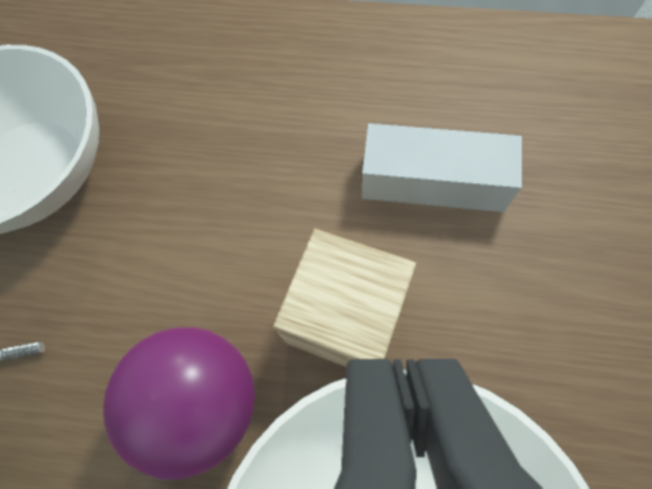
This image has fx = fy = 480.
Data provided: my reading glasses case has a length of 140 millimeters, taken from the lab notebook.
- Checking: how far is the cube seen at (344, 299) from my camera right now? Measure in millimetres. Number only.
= 216
